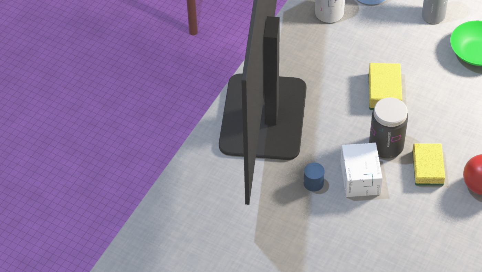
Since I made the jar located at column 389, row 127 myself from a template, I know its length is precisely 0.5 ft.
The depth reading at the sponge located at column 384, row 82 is 9.7 ft.
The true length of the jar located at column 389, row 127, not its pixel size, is 0.5 ft.
